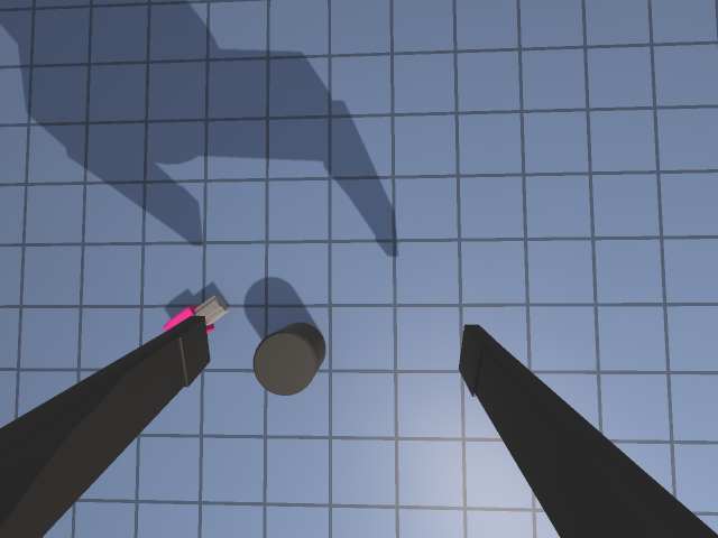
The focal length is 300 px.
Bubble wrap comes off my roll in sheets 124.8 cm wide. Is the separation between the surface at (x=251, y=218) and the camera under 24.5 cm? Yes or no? Yes.
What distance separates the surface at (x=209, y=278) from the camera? 19 cm.
